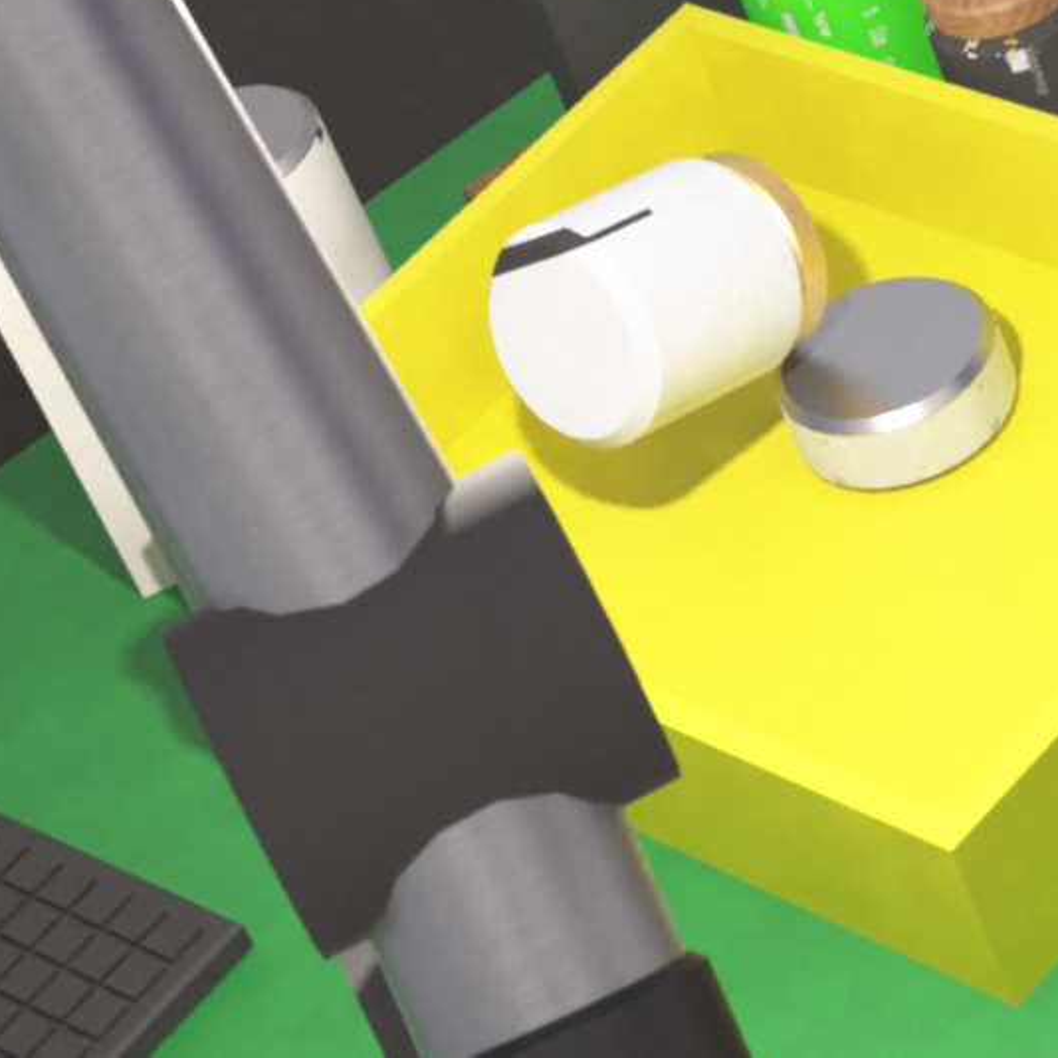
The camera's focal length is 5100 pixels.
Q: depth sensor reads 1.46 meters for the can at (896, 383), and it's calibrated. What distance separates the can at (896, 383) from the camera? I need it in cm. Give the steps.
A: Depth = 146.0 cm (given)
So the depth is 146.0 cm.
